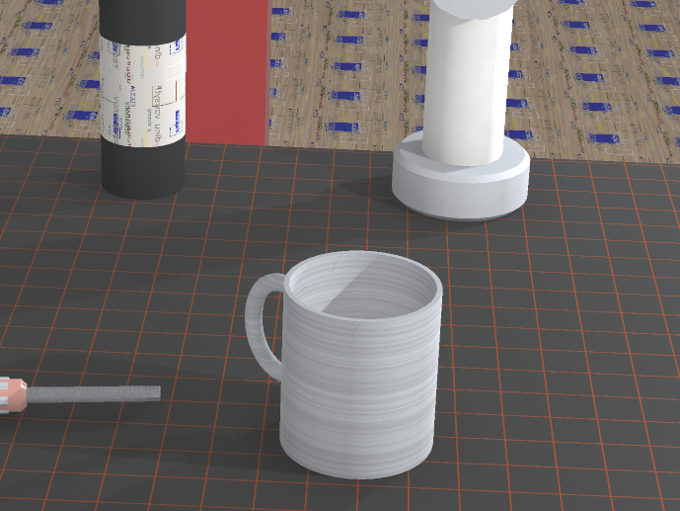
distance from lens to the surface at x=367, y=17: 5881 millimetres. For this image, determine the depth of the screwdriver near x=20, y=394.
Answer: 1455 millimetres from the camera.
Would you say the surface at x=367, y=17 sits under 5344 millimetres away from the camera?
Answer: No
